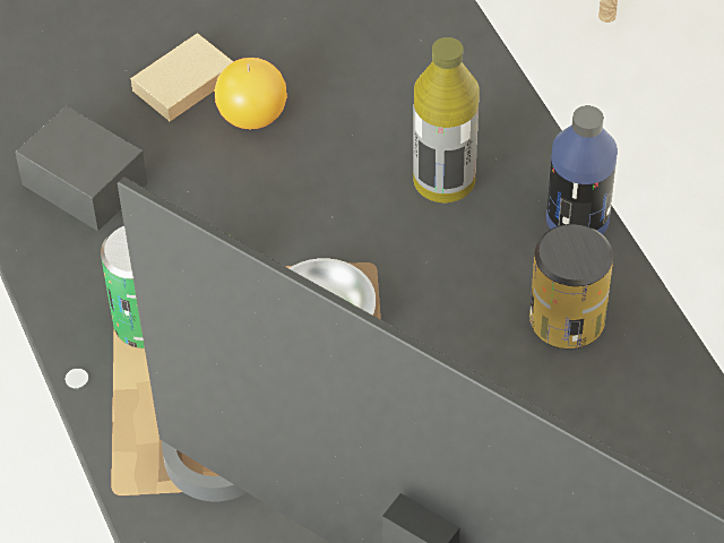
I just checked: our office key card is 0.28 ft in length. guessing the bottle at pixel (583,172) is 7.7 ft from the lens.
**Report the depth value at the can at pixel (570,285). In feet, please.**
approx. 6.6 ft

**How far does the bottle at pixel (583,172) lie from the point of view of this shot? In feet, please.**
approx. 6.9 ft

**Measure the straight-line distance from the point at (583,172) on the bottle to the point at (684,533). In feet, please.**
approx. 2.2 ft

